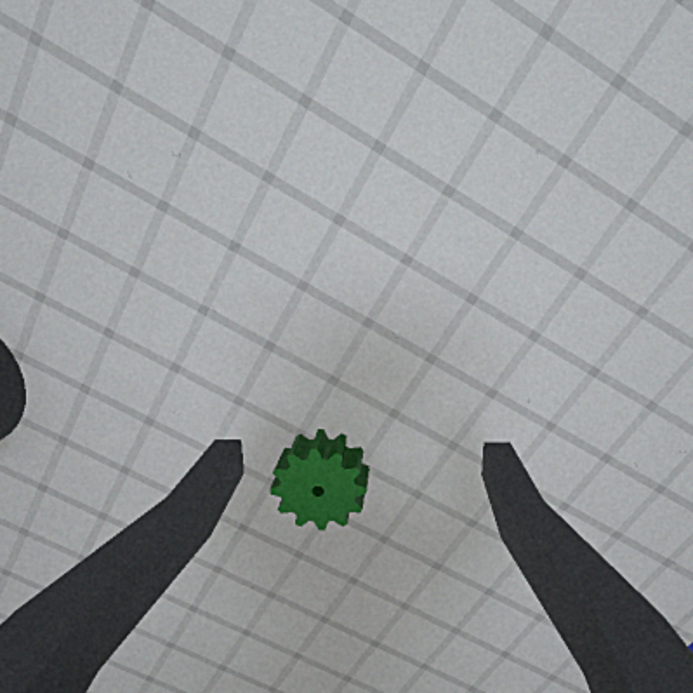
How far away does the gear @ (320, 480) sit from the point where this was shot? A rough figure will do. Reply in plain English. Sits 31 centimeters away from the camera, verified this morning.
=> I'll go with the given 31 centimeters.
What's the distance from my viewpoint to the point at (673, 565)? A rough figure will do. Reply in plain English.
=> The depth is 33 centimeters.
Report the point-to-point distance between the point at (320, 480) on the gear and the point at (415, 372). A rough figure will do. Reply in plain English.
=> Straight line: 10 centimeters.
